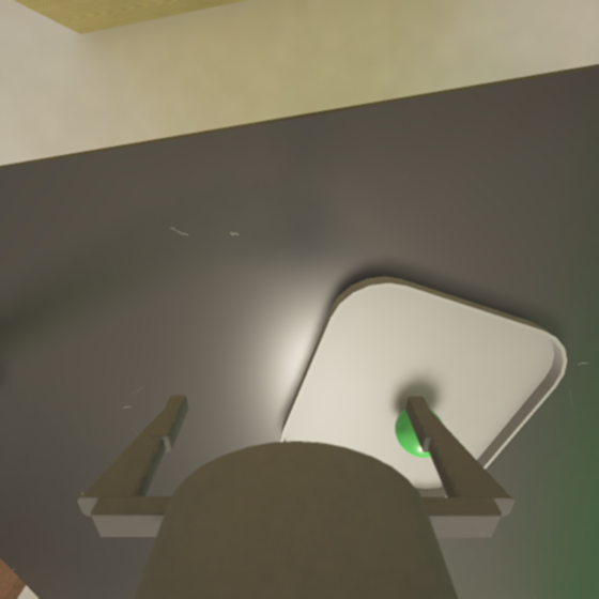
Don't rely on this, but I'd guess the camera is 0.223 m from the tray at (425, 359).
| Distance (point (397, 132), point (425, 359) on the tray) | 0.17 m. |
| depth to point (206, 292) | 0.242 m. |
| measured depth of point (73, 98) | 0.748 m. |
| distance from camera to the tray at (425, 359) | 0.259 m. |
